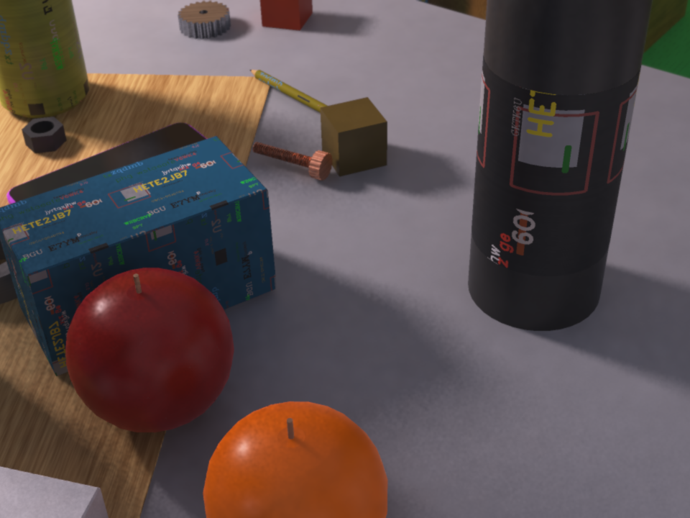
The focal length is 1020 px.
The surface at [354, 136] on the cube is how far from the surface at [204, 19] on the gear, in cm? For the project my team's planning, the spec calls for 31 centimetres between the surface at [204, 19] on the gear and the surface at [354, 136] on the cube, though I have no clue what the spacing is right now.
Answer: ~24.5 centimetres
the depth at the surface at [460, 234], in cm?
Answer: ~64.2 centimetres
